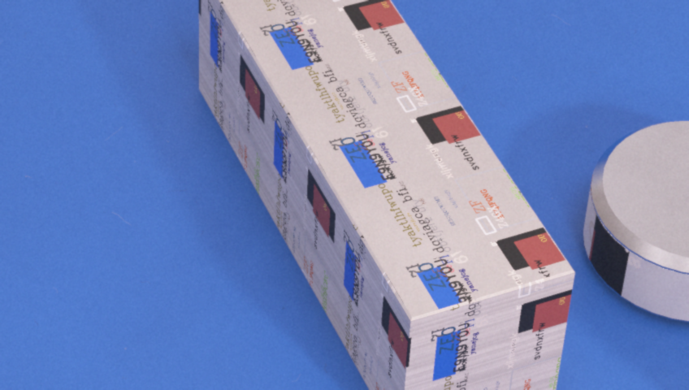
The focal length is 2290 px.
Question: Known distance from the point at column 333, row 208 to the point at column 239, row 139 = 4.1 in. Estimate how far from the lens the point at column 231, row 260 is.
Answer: 35.4 in

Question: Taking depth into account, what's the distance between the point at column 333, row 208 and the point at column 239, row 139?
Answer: 4.1 in

